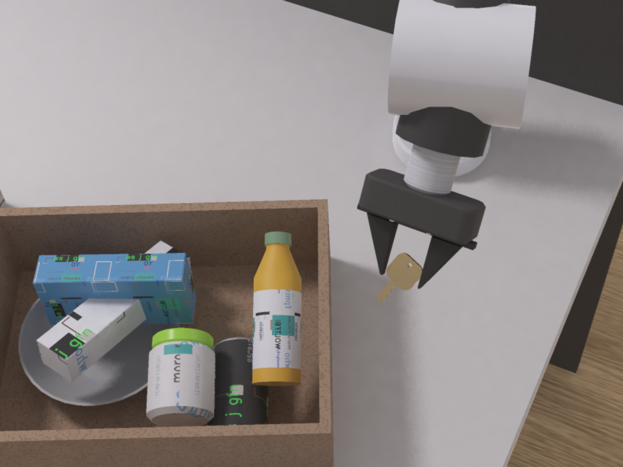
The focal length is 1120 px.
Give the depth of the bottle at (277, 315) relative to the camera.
1.217m
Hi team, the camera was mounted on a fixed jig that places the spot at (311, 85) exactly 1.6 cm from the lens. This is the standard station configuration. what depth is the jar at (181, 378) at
1.19m
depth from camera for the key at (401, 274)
0.973m
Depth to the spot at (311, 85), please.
1.6 cm can't be right. It looks like about 1.584m.
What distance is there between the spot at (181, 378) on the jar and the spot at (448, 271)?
0.383m
